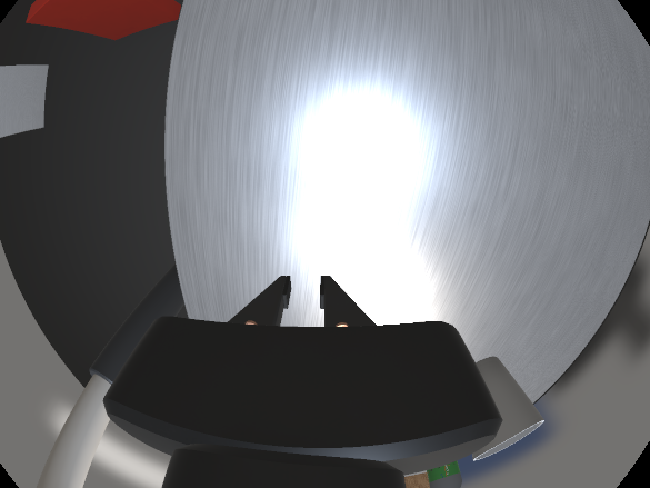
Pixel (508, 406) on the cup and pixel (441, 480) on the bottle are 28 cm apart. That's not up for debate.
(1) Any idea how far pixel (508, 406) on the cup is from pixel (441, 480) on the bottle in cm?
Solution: 28 cm.
